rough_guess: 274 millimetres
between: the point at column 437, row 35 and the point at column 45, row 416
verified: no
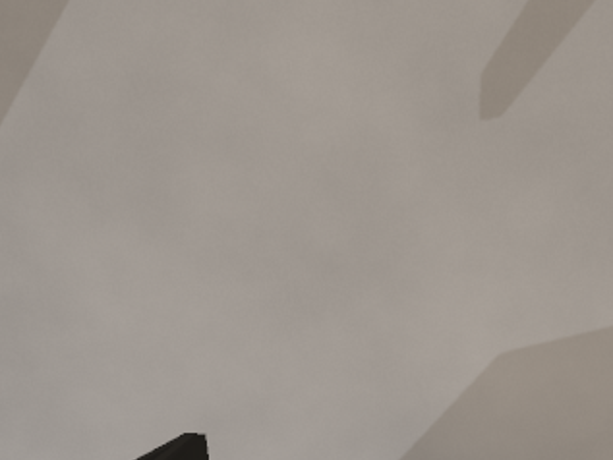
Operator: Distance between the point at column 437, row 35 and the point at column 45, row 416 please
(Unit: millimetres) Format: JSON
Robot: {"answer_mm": 165}
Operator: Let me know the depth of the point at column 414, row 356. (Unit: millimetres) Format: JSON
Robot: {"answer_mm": 171}
